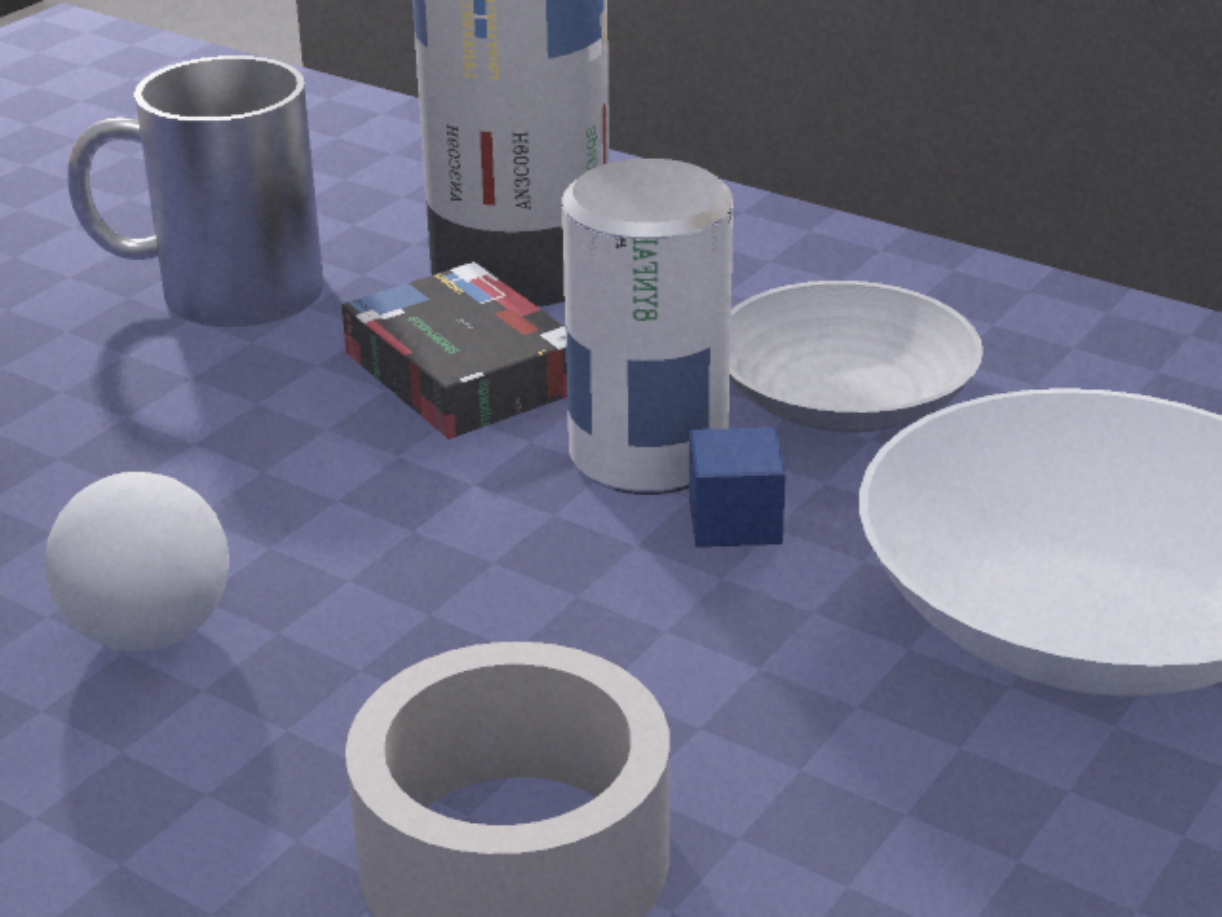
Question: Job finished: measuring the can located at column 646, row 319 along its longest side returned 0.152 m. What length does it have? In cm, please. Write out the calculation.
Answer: Physical size = 15.2 cm (given)
No estimate is needed, so the answer is 15.2 cm.
